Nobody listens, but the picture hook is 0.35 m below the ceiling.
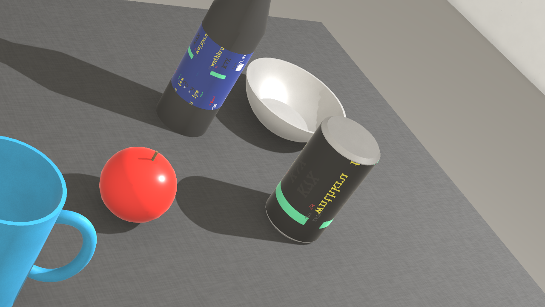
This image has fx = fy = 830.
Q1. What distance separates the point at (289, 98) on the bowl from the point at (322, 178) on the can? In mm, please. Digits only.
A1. 253

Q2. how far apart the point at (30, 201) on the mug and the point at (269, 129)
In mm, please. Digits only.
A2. 388

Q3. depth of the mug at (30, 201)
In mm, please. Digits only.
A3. 613

